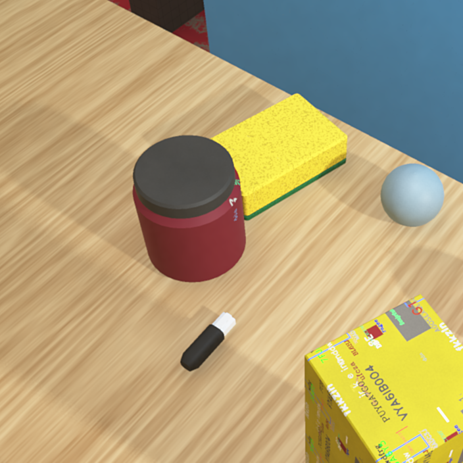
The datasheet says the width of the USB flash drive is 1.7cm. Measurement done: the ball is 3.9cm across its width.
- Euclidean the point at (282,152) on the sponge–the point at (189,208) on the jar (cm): 10.7
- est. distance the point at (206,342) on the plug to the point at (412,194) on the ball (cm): 15.2
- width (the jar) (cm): 5.9
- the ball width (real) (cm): 3.9
